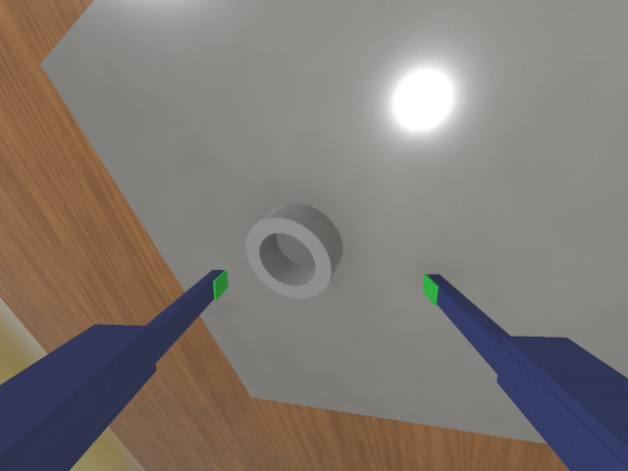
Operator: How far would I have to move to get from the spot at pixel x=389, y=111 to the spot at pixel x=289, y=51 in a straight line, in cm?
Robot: 4.7 cm
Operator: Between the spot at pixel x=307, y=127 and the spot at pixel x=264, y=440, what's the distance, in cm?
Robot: 33.1 cm
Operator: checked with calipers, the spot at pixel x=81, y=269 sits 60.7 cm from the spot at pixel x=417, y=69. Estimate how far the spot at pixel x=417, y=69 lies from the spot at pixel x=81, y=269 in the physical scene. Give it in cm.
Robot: 60.7 cm
